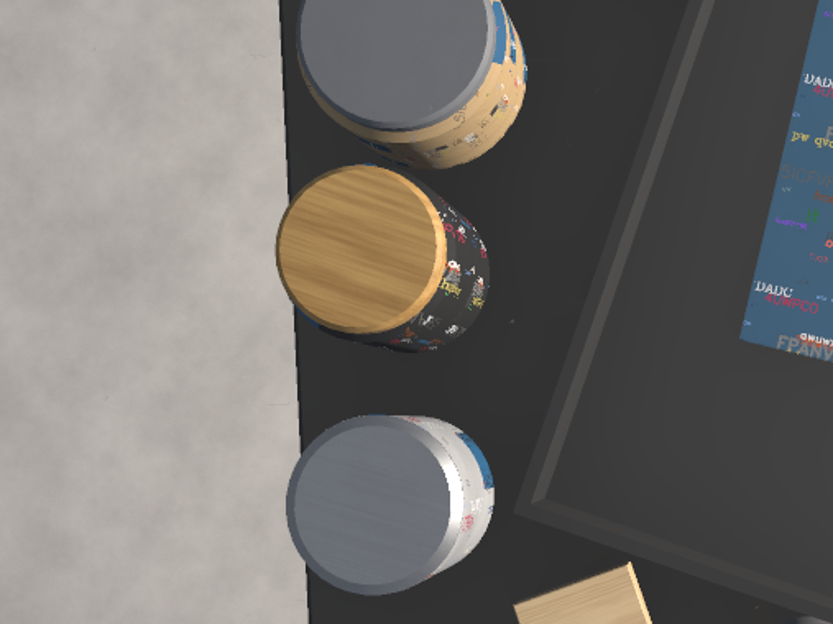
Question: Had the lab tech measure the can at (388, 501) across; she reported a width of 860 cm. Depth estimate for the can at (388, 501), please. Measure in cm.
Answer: 83 cm

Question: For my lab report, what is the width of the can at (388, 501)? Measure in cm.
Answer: Roughly 6.4 cm. The 860 cm figure must have the wrong number or unit.

